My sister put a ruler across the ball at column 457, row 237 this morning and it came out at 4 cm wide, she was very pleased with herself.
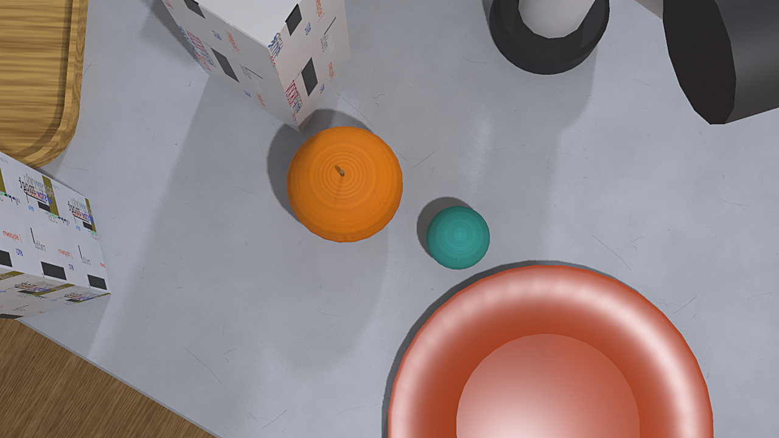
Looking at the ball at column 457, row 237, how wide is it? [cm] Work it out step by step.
Actual size = 4.0 cm (your figure)
There's nothing to calculate: the width is 4.0 cm.
